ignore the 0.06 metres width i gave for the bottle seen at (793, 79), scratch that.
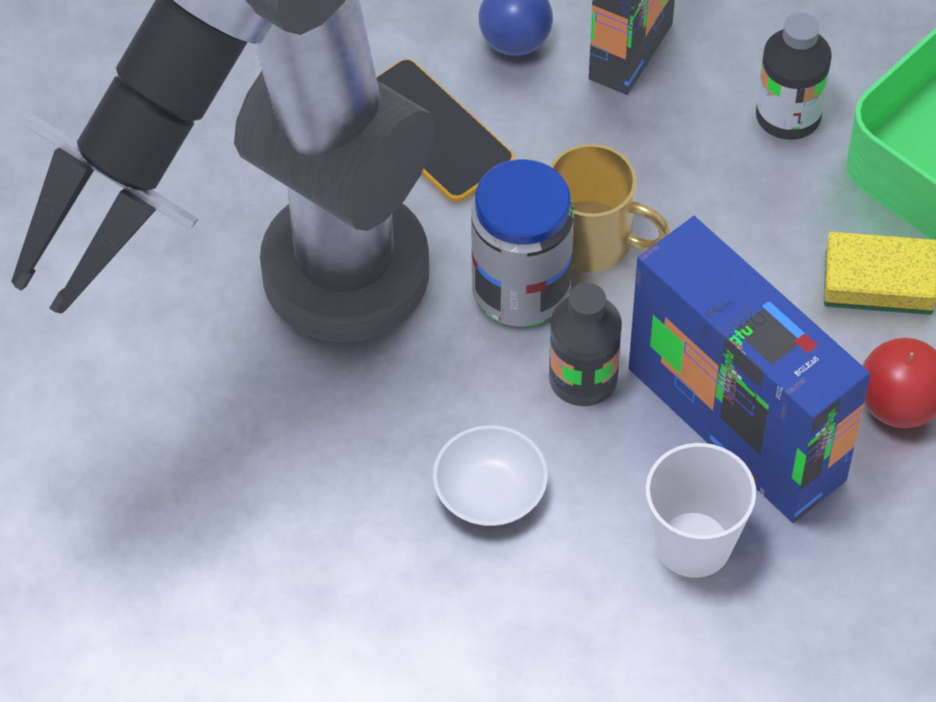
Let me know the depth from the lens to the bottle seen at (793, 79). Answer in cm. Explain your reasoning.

Actual size ≈ 5.7 cm
Opposite edges: (761, 71), (827, 81)
Apparent size = √((827 - 761)² + (81 - 71)²) = 67 px
Focal length ≈ 2740 px
Depth = focal length · actual size / apparent size = 2740 · 5.7 / 67 = 233.1 cm
